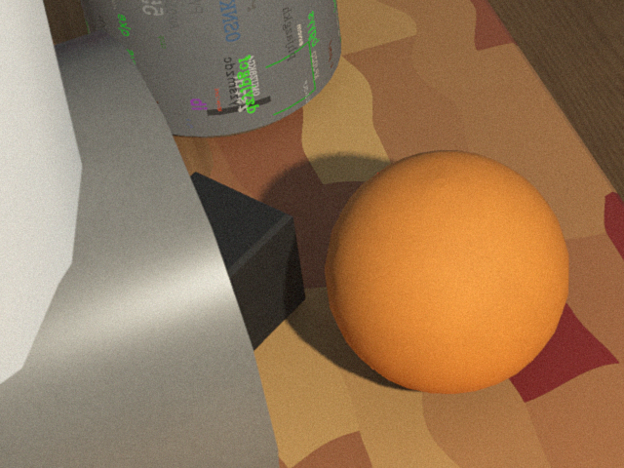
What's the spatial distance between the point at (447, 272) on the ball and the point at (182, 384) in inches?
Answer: 7.1 inches.
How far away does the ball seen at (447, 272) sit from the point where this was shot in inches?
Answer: 18 inches.
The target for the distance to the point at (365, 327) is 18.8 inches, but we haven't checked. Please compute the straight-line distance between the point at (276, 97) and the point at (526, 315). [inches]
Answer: 5.8 inches.
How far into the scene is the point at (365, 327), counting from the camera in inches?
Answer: 18.6 inches.
